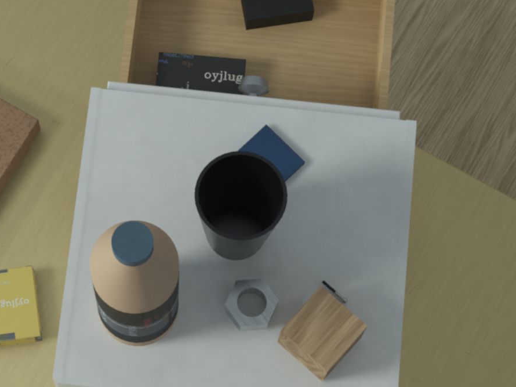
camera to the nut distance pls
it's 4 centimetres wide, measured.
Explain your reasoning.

Actual size ≈ 4.0 cm (as stated)
Edge pixels: (229, 295), (272, 314)
Size in the image = sqrt((272 - 229)^2 + (314 - 295)^2) = 47 px
Focal length ≈ 1650 px
Depth = focal length * actual size / size in the image = 1650 * 4.0 / 47 = 140.4 cm
